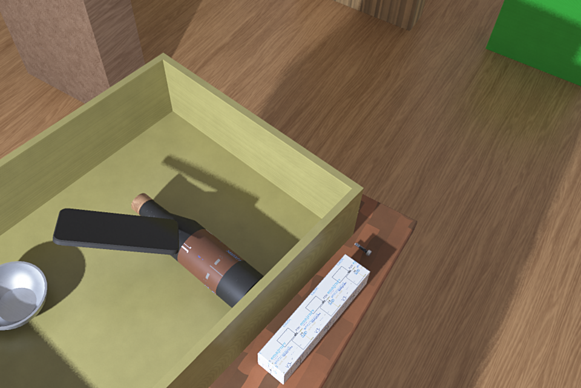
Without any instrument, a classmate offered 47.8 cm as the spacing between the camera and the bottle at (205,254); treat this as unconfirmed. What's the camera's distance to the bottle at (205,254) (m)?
0.774
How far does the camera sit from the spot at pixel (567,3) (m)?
2.111
